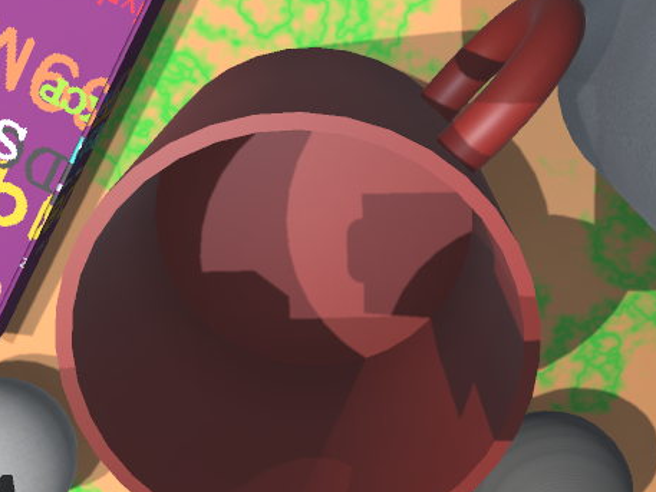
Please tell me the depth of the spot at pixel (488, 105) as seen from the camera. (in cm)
about 17.5 centimetres
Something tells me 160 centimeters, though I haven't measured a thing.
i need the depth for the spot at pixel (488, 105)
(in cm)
about 17.5 centimetres
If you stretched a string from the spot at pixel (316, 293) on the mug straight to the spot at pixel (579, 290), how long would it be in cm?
about 7.1 centimetres
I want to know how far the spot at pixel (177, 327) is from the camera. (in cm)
about 24.9 centimetres
